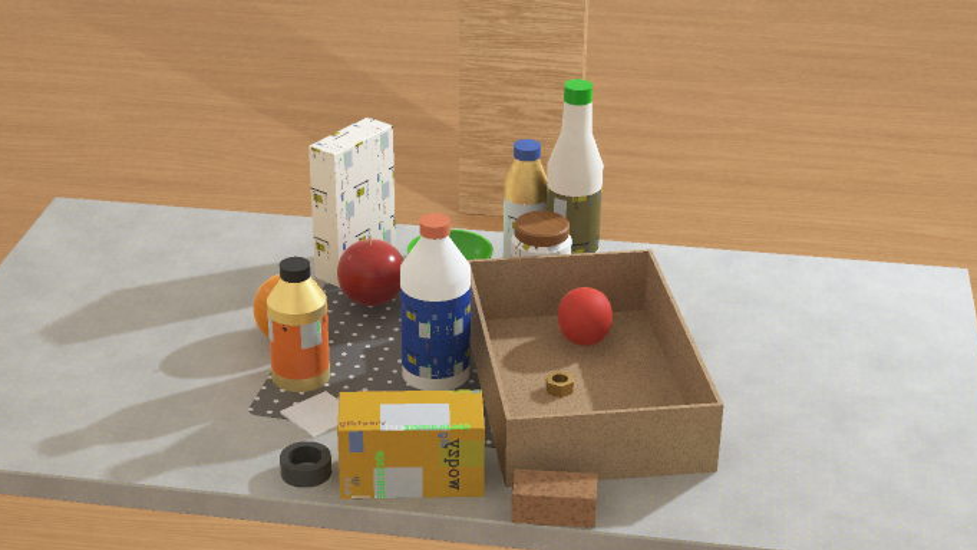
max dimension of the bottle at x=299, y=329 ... 0.4 ft.
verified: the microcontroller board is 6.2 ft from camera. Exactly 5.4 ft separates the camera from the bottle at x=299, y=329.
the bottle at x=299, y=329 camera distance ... 5.4 ft.
